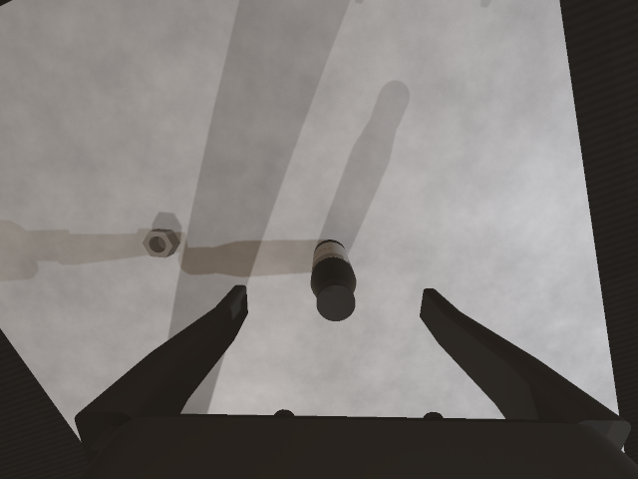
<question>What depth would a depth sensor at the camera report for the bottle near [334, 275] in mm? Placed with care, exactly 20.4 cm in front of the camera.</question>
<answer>204</answer>
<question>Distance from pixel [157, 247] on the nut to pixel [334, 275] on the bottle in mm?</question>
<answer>242</answer>
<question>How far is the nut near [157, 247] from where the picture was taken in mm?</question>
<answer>310</answer>
